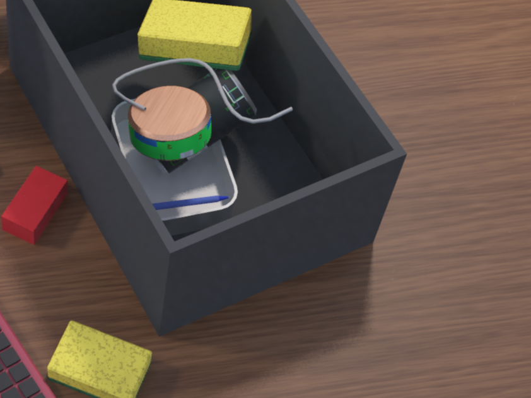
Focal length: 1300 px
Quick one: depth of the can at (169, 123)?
1.32 m

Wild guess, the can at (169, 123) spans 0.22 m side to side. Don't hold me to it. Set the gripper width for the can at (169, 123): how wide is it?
0.08 m

